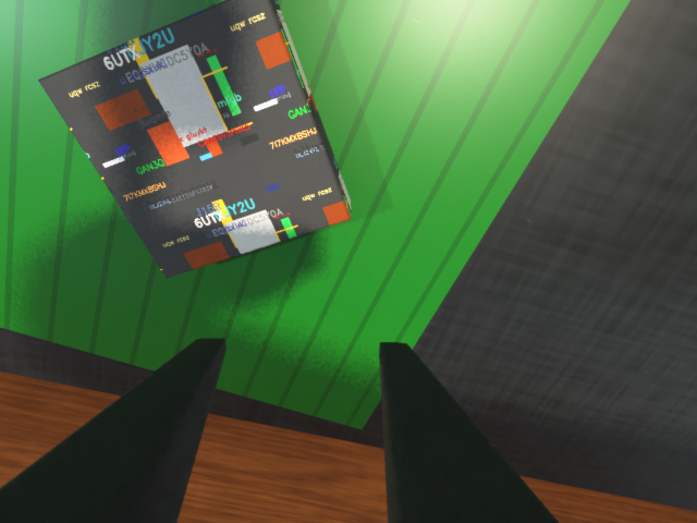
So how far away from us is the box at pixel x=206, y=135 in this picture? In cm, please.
around 17 cm
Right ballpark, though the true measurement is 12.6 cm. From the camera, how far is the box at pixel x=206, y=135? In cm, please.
12.6 cm
